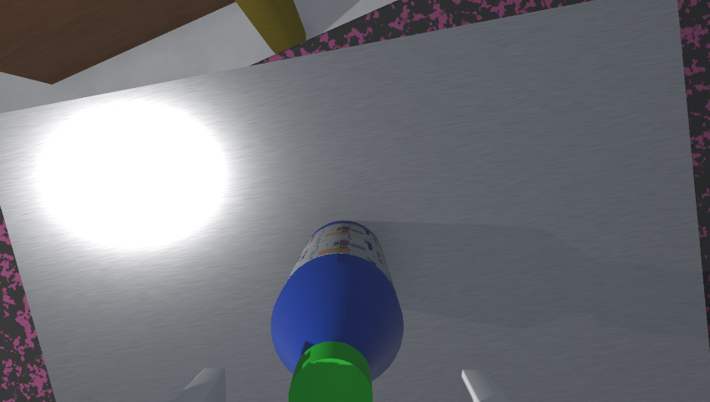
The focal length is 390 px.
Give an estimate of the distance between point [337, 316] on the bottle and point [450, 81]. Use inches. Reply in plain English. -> About 8.9 in, straight-line.
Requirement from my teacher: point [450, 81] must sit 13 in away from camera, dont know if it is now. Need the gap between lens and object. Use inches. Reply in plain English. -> 12.4 in, roughly.
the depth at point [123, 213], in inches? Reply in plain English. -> Depth: 12.8 in.
